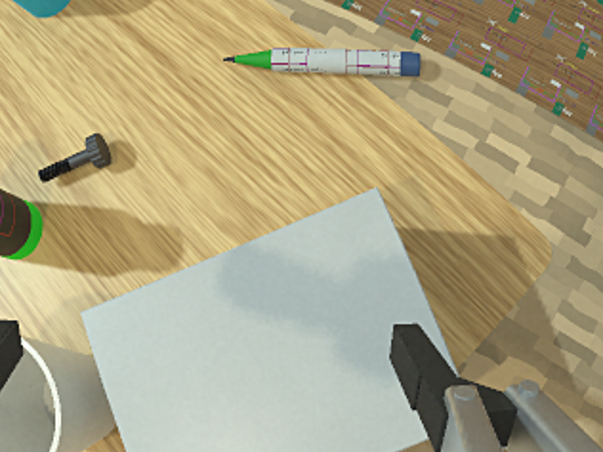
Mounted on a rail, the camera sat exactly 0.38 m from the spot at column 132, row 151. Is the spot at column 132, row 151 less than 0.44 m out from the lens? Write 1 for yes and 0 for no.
1

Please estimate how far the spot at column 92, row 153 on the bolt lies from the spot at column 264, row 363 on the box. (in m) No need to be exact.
Going straight from the spot at column 92, row 153 on the bolt to the spot at column 264, row 363 on the box covers 0.19 m.

